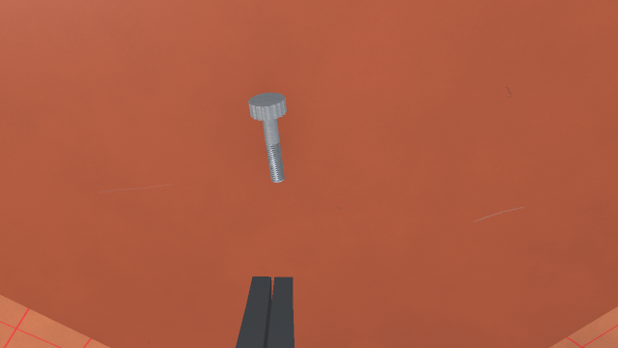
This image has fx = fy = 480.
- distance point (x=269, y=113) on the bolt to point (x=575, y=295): 0.185 m.
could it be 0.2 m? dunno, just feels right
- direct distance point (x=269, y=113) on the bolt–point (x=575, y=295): 0.185 m.
